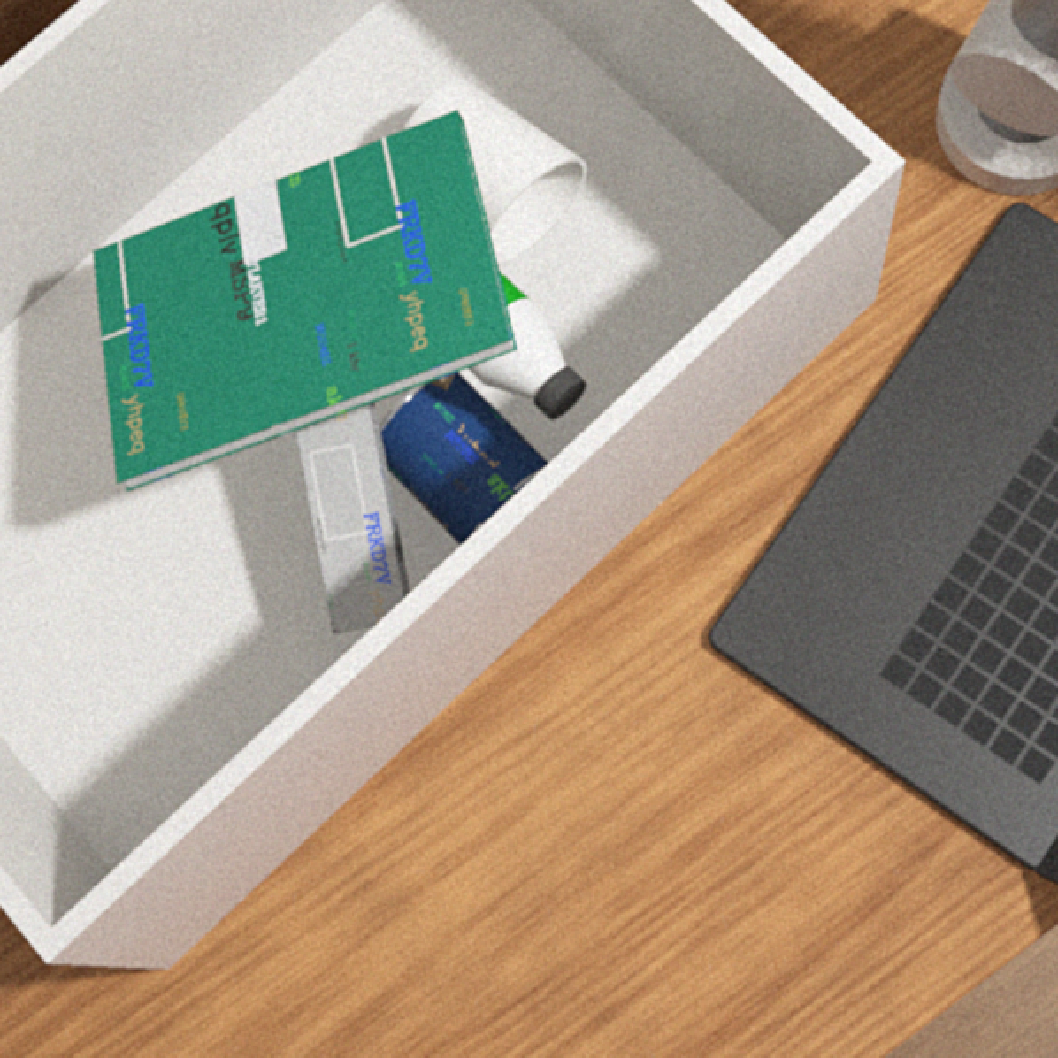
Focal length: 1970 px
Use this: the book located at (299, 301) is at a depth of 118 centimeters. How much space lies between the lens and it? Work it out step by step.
Distance ≈ 118.0 cm (given)
Answer: 118.0 cm
